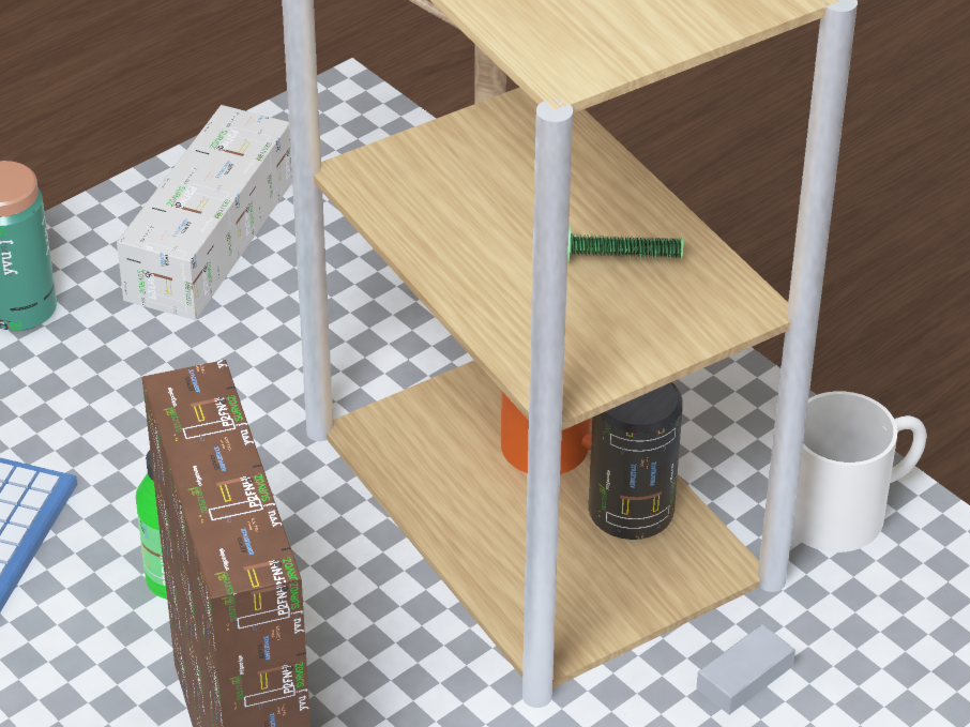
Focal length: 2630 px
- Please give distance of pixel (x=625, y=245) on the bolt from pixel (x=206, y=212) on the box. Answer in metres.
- 0.49 m
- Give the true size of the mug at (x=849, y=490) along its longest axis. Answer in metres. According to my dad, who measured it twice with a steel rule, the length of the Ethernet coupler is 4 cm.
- 0.12 m
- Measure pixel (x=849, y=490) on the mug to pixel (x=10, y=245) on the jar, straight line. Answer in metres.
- 0.69 m
